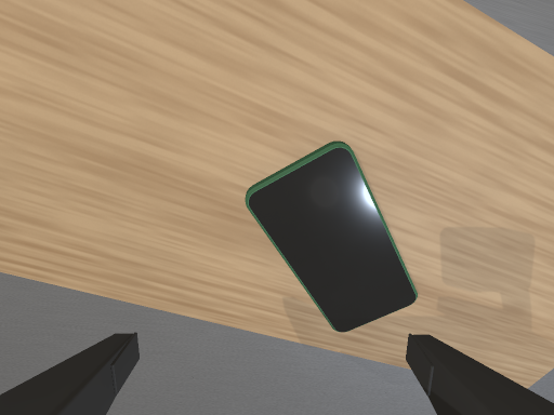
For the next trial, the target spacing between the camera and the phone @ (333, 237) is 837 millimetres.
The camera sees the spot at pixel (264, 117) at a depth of 158 millimetres.
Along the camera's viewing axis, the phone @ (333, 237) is 187 millimetres out.
